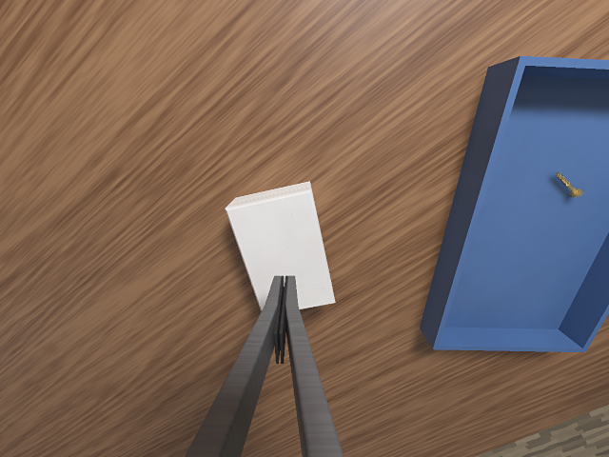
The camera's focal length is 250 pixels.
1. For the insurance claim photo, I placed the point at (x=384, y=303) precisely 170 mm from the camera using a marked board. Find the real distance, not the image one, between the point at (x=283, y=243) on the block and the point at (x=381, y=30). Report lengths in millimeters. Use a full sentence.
The Euclidean distance from the point at (x=283, y=243) on the block to the point at (x=381, y=30) measures 109 mm.
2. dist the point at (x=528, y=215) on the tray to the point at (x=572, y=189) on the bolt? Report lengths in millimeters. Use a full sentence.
The segment joining the point at (x=528, y=215) on the tray and the point at (x=572, y=189) on the bolt has a length of 23 mm.
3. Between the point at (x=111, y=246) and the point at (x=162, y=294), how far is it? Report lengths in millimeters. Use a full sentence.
A string stretched from the point at (x=162, y=294) to the point at (x=111, y=246) would measure 43 mm.
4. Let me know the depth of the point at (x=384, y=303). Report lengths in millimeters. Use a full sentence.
The z-distance from the camera to the point at (x=384, y=303) is 170 mm.
